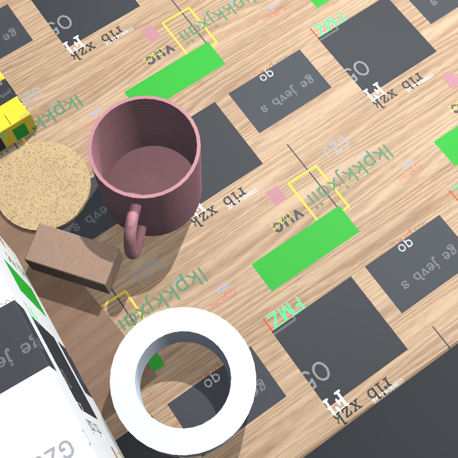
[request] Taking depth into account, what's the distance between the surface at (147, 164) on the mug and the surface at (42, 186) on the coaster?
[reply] roughly 99 millimeters
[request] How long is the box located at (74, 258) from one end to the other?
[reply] roughly 78 millimeters
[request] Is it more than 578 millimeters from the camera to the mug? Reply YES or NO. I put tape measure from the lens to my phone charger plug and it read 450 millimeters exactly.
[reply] YES
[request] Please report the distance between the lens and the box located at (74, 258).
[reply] roughly 640 millimeters
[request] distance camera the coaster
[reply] roughly 692 millimeters
